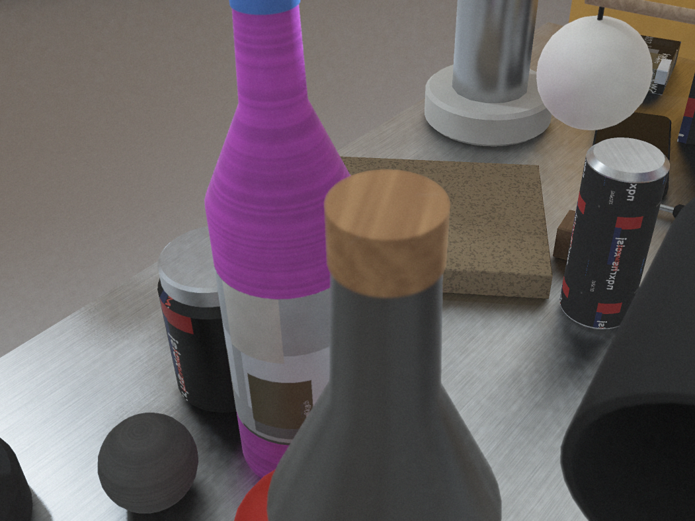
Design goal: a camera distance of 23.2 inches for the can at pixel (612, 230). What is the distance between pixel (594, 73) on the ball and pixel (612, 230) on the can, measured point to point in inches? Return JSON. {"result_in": 6.9}
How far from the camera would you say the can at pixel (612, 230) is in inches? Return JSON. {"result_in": 21.2}
